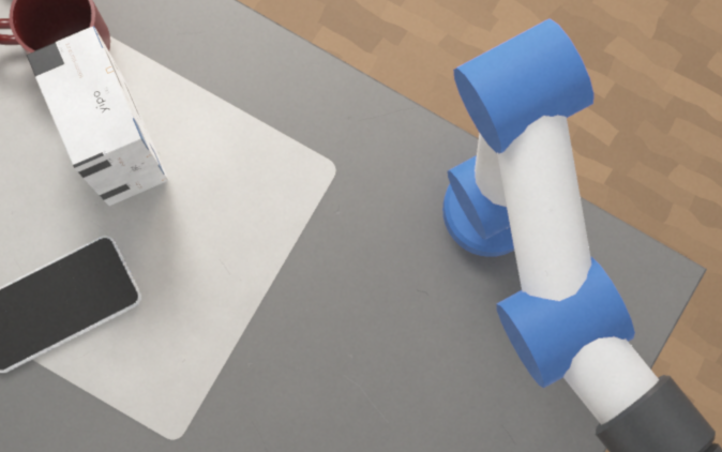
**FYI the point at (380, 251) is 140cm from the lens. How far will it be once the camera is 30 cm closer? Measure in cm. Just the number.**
110

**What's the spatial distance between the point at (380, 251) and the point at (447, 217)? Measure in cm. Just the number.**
7

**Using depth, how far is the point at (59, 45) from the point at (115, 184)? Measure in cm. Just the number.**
15

